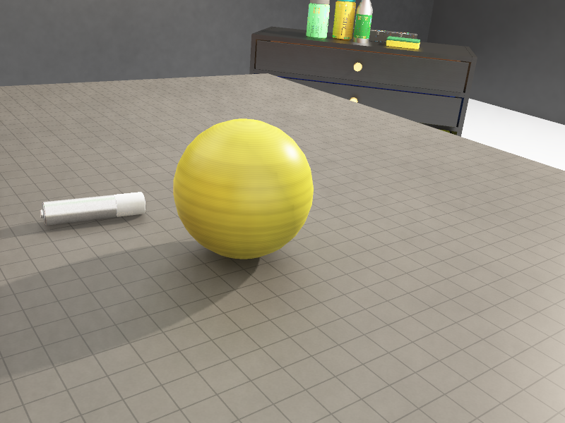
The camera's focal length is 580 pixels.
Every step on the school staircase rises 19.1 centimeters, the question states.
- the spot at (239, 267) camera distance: 23.5 centimeters
